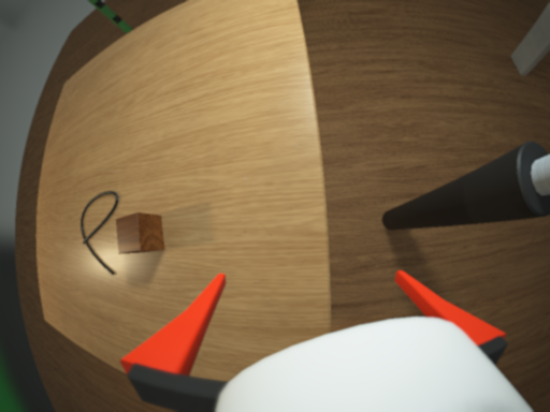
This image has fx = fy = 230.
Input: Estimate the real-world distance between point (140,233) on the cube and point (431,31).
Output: 1.753 metres
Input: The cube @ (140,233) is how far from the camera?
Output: 0.225 metres
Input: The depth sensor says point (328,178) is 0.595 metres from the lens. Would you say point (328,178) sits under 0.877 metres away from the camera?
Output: yes
